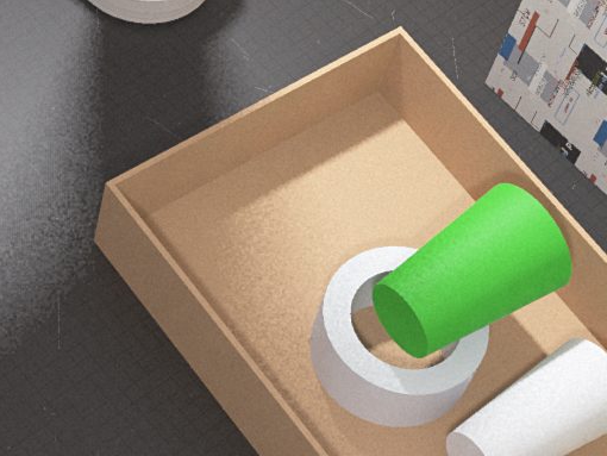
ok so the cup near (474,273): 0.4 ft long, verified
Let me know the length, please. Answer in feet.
0.4 ft
